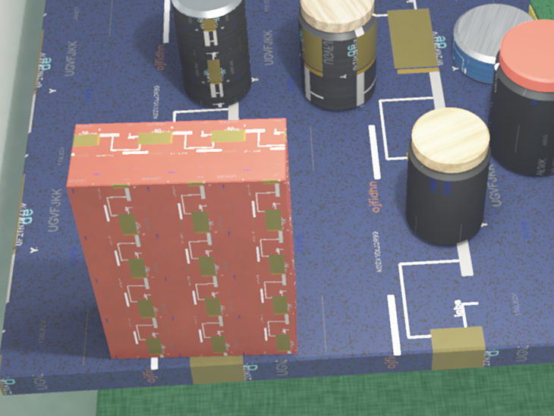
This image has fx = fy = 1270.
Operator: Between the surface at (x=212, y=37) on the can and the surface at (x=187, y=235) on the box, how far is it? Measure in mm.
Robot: 286 mm
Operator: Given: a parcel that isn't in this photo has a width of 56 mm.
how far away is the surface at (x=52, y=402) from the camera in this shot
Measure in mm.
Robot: 1489 mm
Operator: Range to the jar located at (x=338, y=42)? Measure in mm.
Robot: 1138 mm
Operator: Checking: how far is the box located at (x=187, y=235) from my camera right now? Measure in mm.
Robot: 920 mm
